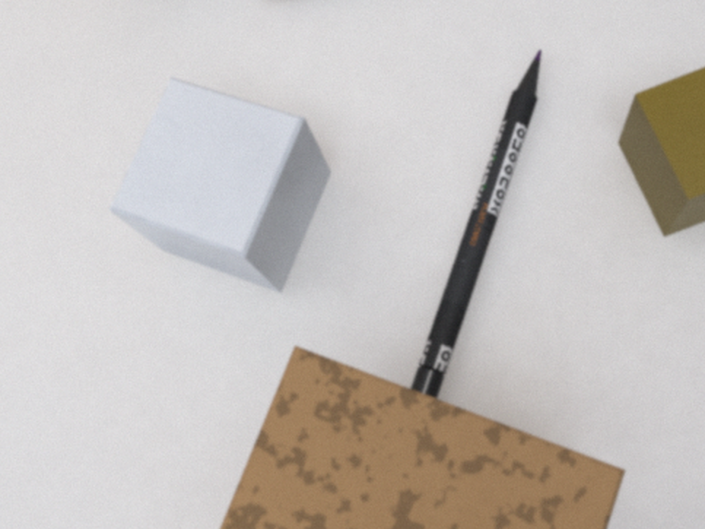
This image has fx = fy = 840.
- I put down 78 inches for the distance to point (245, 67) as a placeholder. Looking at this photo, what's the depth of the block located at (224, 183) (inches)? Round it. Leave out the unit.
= 9
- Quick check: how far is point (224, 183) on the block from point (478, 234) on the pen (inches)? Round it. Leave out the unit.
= 3
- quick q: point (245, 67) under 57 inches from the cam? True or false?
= True
